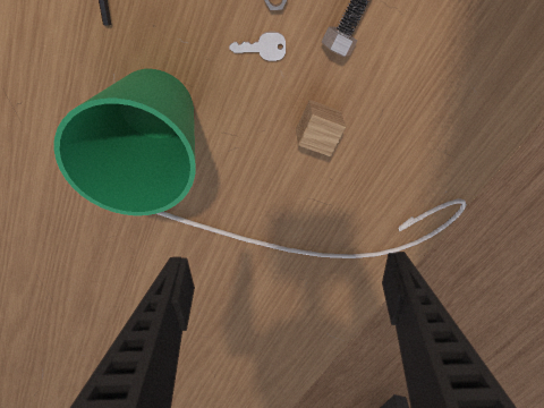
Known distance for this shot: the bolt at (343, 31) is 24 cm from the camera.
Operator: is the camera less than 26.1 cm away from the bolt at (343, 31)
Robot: Yes.
